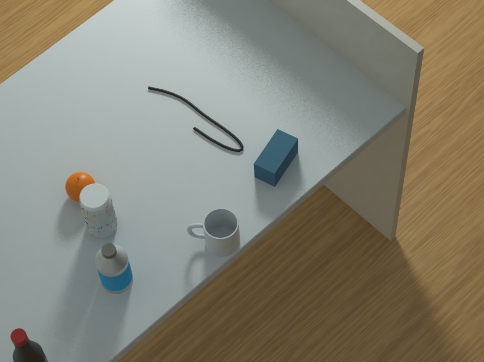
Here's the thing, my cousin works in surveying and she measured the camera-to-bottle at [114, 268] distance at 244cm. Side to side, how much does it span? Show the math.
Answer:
Distance = 244.0 cm, as given
Endpoints: (98, 272), (129, 264)
Size in the image = sqrt((129 - 98)**2 + (272 - 264)**2) = 32 px
Focal length ~ 1180 px
Actual size = distance * size in the image / focal length = 244.0 * 32 / 1180 = 6.6 cm
